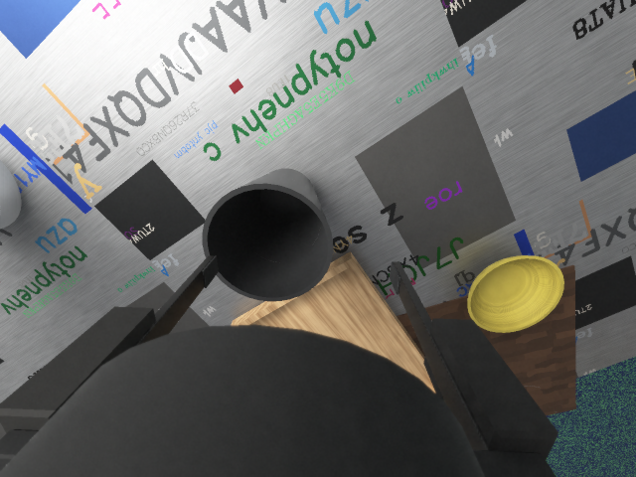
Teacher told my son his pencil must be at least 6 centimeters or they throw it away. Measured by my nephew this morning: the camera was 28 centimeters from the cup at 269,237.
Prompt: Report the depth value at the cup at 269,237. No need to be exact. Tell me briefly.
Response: 28 centimeters.

